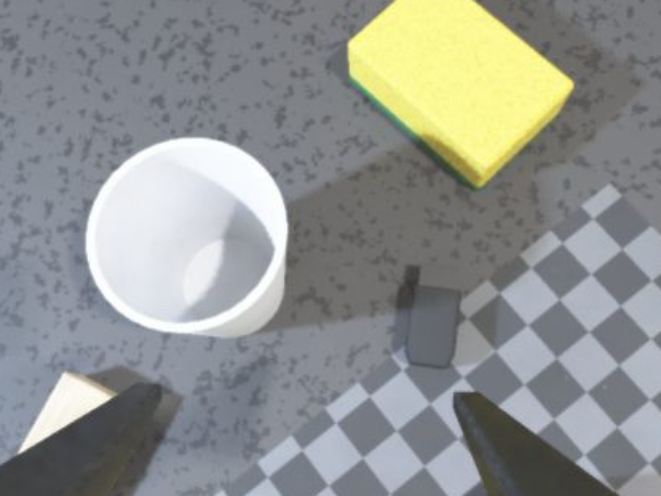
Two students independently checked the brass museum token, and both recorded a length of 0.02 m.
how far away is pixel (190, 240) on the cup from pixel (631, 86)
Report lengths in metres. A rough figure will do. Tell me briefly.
Approximately 0.25 m.

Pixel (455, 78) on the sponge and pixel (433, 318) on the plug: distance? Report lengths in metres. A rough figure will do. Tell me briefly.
0.12 m

